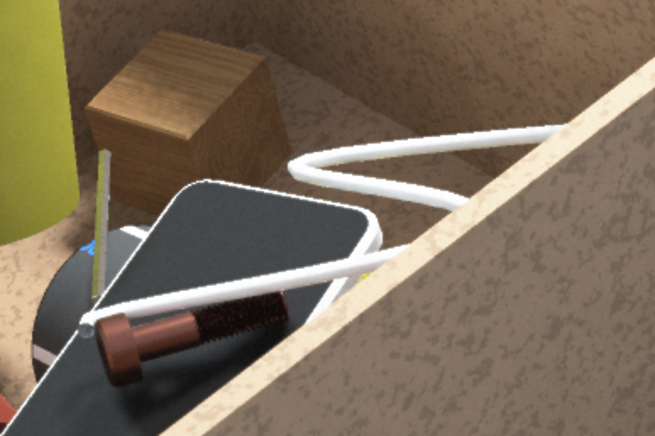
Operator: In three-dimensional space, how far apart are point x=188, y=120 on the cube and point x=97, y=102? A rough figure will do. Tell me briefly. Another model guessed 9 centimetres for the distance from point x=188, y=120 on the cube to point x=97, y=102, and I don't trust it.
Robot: roughly 4 centimetres
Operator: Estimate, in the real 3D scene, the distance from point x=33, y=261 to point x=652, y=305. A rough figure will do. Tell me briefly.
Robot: Somewhere around 29 centimetres.
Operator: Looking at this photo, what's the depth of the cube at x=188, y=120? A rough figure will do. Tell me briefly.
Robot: 83 centimetres or so.
